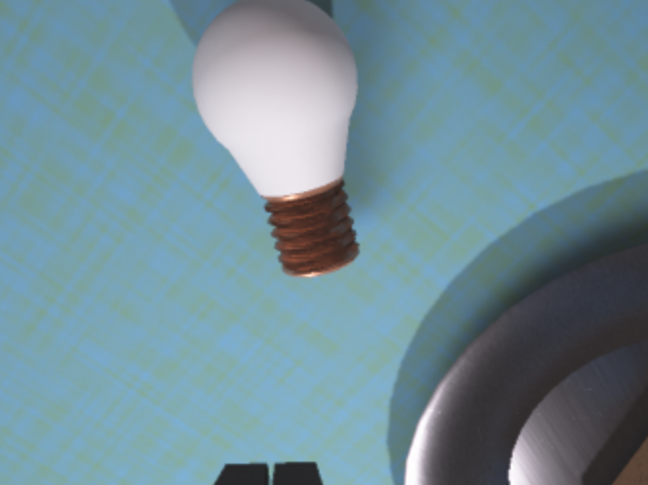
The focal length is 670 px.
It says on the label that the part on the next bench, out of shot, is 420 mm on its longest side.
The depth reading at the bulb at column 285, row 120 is 176 mm.
